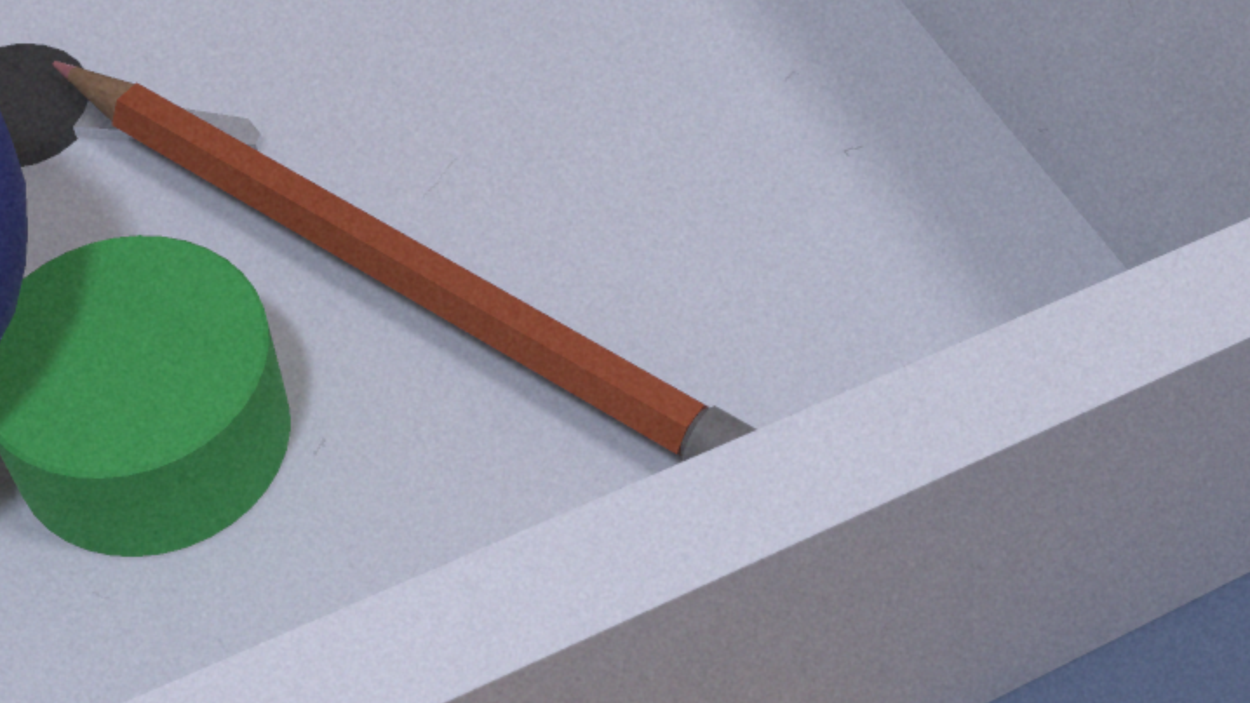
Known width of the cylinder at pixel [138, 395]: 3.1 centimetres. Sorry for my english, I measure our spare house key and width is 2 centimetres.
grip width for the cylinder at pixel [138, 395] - 3.1 centimetres
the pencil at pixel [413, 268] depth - 21 centimetres
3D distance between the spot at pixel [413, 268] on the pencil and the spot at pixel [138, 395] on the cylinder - 3.8 centimetres
